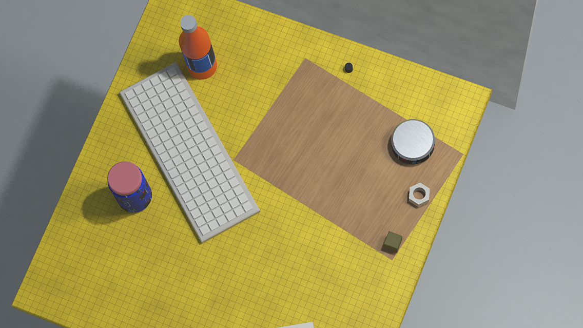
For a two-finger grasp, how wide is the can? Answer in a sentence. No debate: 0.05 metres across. The can has a width of 0.05 metres.
